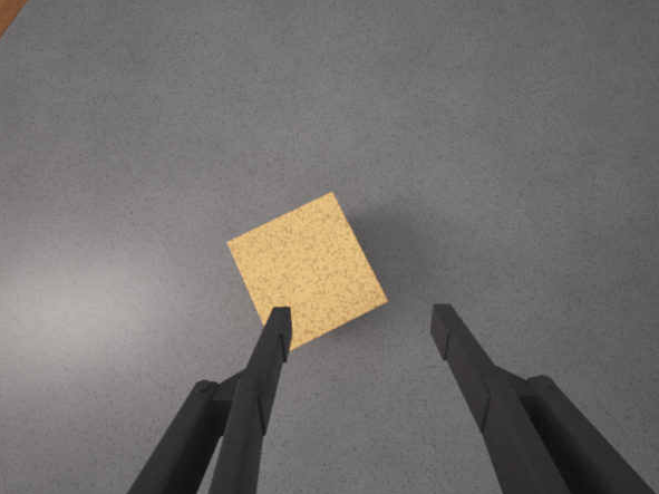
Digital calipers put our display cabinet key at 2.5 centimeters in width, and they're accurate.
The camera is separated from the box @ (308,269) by 20.4 centimeters.
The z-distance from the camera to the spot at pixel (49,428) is 27.7 centimeters.
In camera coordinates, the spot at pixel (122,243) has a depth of 29.4 centimeters.
